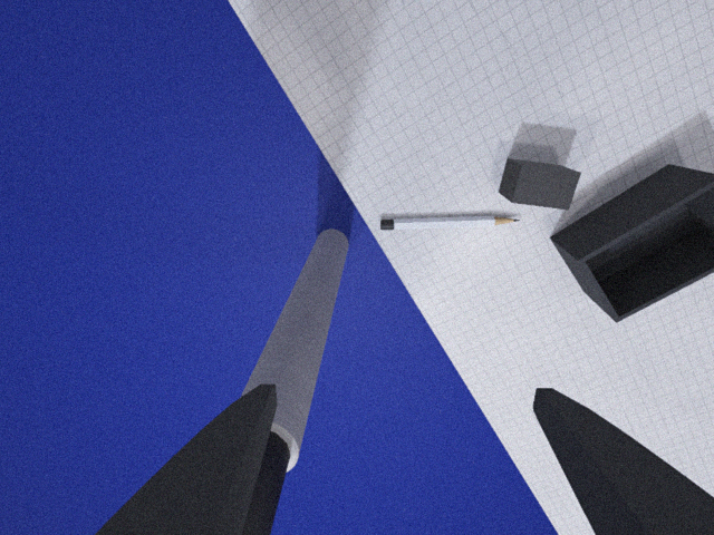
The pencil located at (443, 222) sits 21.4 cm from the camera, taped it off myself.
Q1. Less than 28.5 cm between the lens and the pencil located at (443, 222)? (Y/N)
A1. Y

